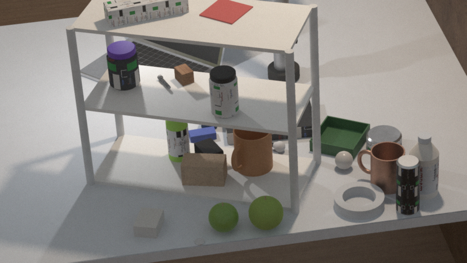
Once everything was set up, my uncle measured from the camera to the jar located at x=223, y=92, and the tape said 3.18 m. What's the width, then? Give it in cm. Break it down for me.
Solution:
Distance from the camera = 318.0 cm (from the question)
Endpoints: (210, 93), (238, 90)
Size in the image = √((238 - 210)² + (93 - 90)²) = 28 px
Focal length ≈ 1440 px
Actual size = distance from the camera × size in the image / focal length = 318.0 × 28 / 1440 = 6.2 cm
